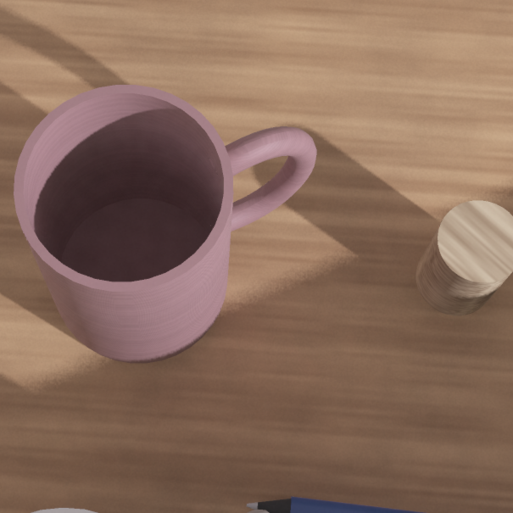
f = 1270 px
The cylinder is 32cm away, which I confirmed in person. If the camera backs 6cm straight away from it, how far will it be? 38cm.
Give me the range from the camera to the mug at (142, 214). 35.7cm.
